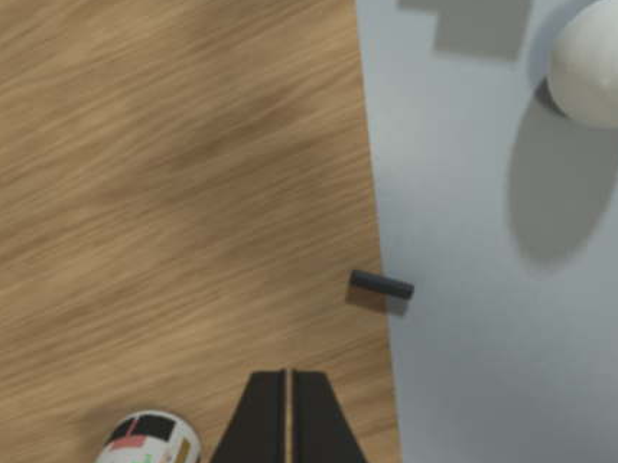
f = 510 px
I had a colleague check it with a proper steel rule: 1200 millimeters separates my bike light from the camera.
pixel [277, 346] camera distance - 274 millimeters
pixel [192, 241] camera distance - 260 millimeters
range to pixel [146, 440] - 254 millimeters
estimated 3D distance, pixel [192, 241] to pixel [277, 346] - 73 millimeters
